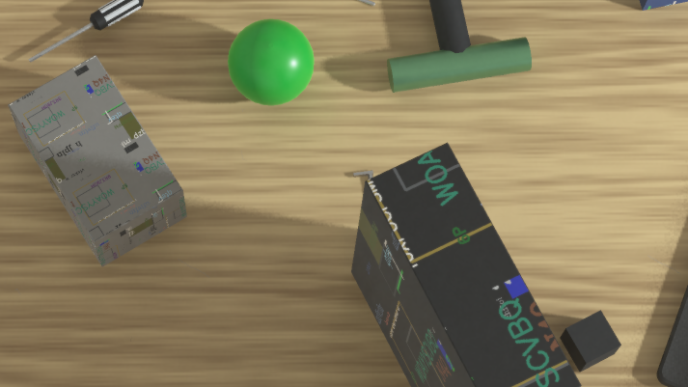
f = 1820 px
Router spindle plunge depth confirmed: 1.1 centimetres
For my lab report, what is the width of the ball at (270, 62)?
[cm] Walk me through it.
Distance ≈ 139.1 cm
Opposite edges: (240, 31), (301, 92)
Apparent size = √((301 - 240)² + (92 - 31)²) = 86 px
Physical size = distance × apparent size / focal length = 139.1 × 86 / 1820 = 6.6 cm
